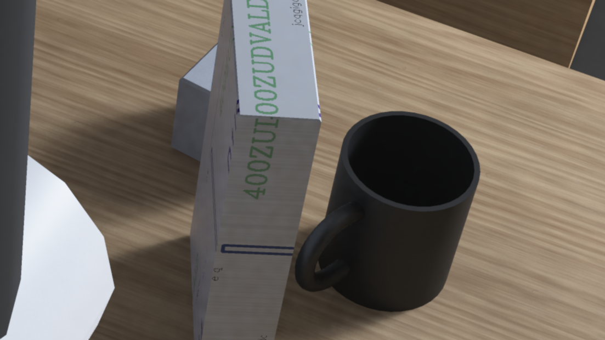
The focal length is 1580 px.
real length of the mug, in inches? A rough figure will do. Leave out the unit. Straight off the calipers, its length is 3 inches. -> 3
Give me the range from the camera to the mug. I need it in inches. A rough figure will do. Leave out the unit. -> 23
